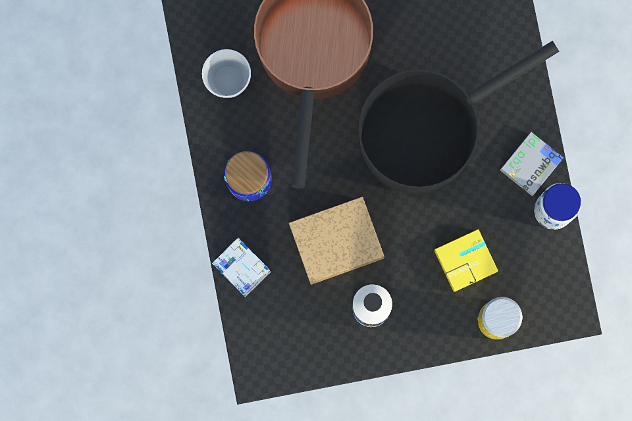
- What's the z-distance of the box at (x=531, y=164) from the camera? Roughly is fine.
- about 334 cm
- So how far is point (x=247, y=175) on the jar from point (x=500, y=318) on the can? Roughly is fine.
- about 48 cm
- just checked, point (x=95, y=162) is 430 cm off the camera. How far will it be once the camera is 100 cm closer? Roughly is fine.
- 330 cm
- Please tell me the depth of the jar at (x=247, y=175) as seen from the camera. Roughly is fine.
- about 329 cm
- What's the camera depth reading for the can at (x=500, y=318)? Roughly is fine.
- about 323 cm
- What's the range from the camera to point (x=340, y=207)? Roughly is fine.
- about 332 cm
